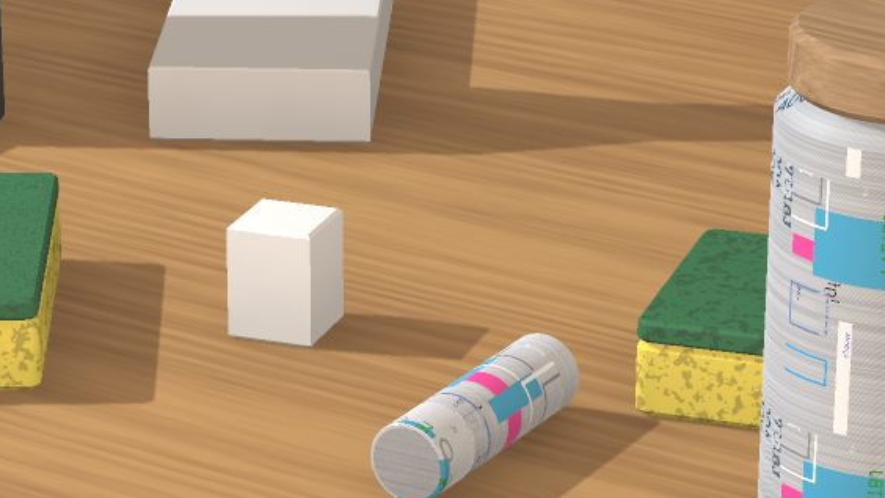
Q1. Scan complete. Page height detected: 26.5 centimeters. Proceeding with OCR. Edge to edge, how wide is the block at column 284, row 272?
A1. Approximately 3.2 centimeters.

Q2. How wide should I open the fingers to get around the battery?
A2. 2 centimeters, roughly.

